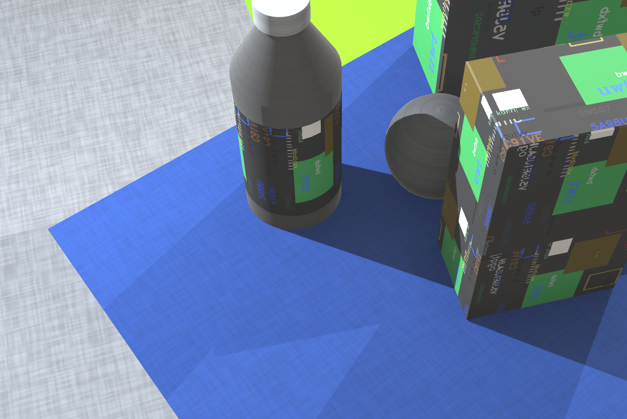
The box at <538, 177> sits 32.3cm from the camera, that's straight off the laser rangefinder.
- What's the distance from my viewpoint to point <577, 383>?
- roughly 38.4cm
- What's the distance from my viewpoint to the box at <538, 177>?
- 32.3cm
